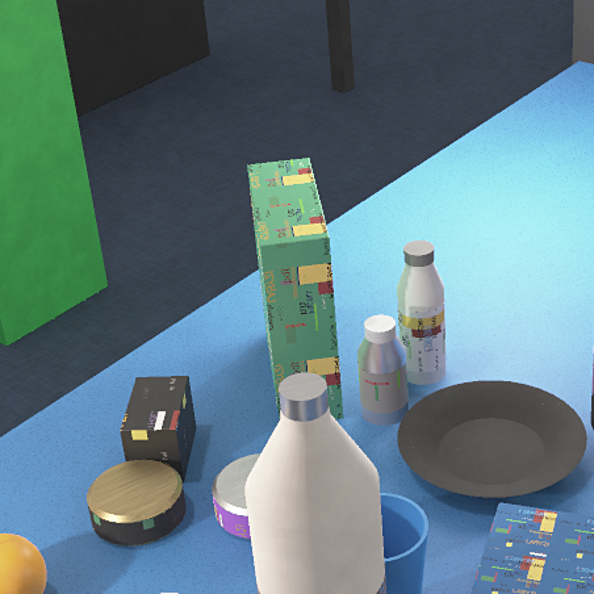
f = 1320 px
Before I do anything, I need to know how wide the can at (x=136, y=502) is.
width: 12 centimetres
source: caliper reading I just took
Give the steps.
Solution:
Real size ≈ 12.0 cm (as stated)
Answer: 12.0 cm
